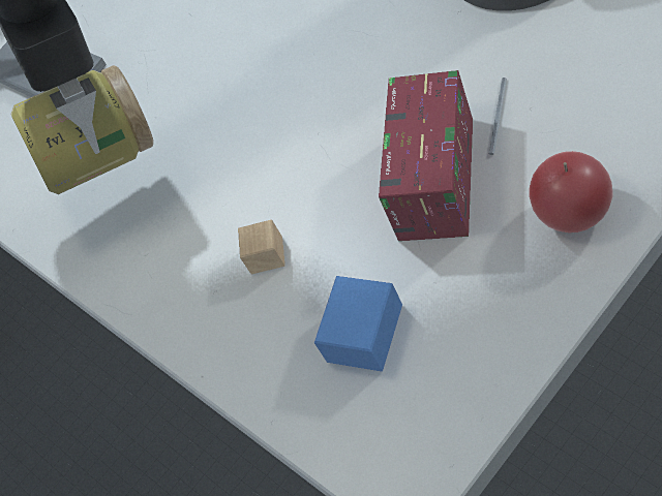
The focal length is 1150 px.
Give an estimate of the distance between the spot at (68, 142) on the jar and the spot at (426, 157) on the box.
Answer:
29.9 cm
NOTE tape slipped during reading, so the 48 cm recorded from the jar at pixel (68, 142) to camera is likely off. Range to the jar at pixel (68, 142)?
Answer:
96.6 cm
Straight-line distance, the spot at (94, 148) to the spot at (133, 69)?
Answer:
25.9 cm
